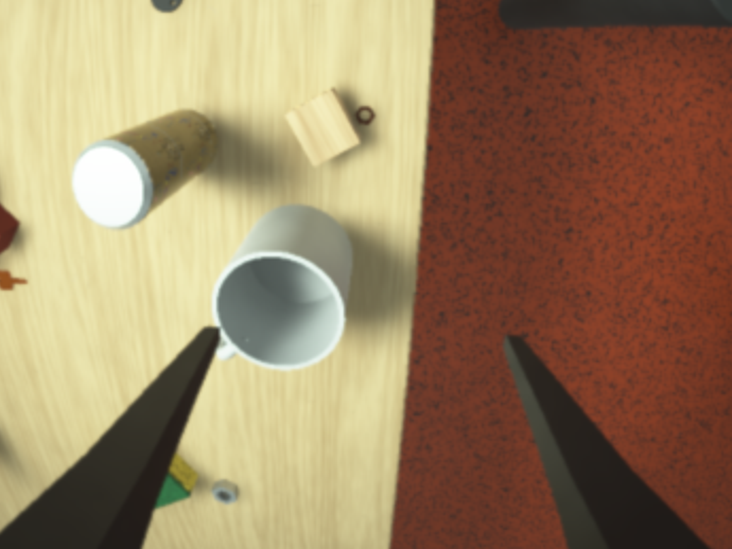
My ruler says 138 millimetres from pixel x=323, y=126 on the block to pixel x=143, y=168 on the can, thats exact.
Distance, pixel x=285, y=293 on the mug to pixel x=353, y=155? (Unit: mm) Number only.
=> 128
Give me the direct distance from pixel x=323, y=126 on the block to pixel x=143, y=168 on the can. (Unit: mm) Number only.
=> 138
